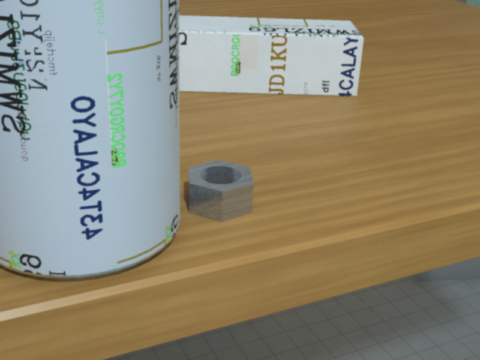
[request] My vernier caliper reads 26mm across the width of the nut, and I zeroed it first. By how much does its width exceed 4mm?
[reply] 22mm.
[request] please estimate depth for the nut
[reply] 258mm.
